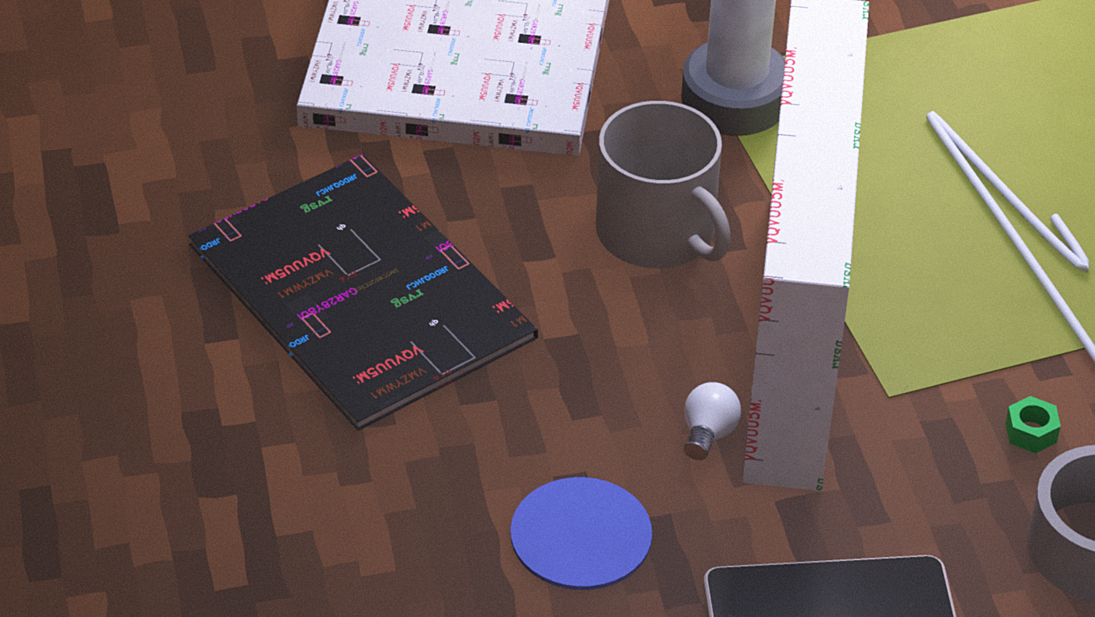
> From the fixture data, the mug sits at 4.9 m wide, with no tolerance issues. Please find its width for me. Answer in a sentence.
I think there's been a mix-up: it looks like 0.09 m, not 4.9 m.
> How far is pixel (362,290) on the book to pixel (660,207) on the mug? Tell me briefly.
About 0.22 m, straight-line.
